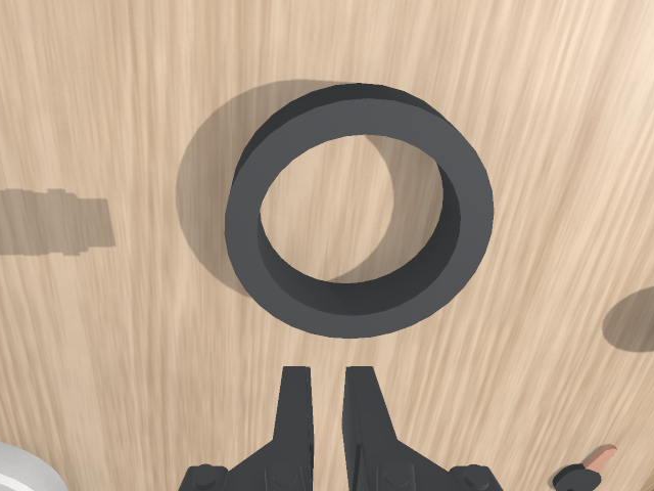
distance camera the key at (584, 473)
~11.9 inches

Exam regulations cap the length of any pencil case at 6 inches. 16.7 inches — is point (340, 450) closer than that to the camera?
yep

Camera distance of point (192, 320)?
~9.3 inches

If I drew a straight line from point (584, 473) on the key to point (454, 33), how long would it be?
~10.1 inches

